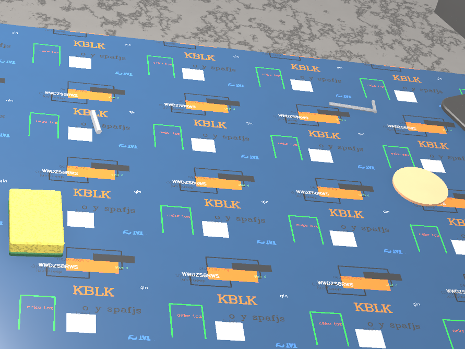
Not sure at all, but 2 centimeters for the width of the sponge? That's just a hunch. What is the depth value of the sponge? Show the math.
Actual span ≈ 6.9 cm
Edges: (8, 223), (62, 223)
Apparent span = 62 - 8 = 54 px
Focal length ≈ 1080 px
Depth = focal length × actual span / apparent span = 1080 × 6.9 / 54 = 138.0 cm
